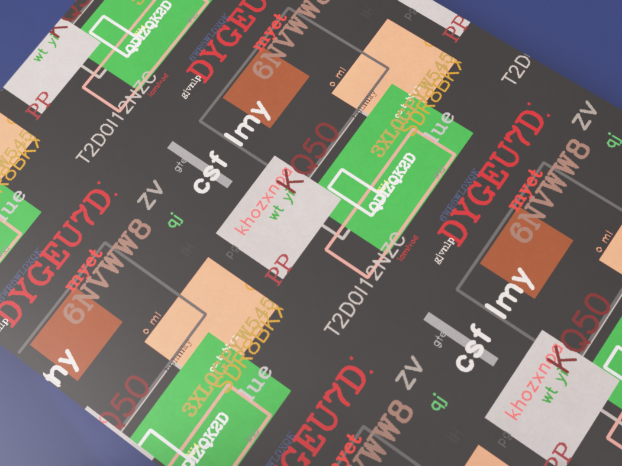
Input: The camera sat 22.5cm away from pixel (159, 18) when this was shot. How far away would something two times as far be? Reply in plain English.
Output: That comes to 45cm.
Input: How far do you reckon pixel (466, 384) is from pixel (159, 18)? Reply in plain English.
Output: The vector from pixel (466, 384) to pixel (159, 18) has a length of 11.4cm.
